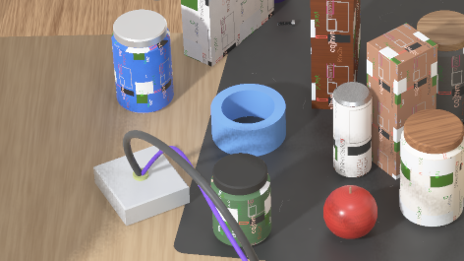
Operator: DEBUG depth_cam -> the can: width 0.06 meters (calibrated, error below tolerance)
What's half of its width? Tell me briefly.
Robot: Going by the figure you gave, it's 0.03 meters.
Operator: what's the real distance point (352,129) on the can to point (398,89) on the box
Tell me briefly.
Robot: I get 0.11 meters.
